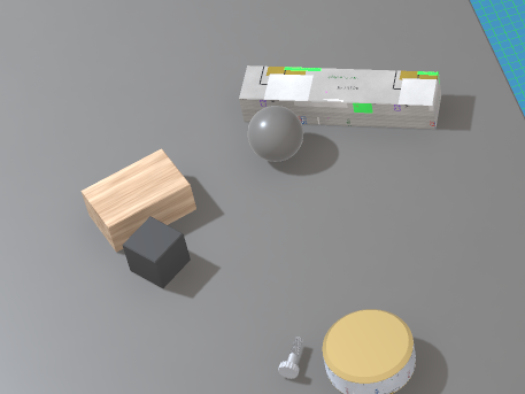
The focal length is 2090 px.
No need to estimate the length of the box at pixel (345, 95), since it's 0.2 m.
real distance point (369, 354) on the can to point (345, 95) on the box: 0.3 m
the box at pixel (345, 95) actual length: 0.2 m
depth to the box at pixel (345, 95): 2.1 m
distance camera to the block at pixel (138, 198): 2 m
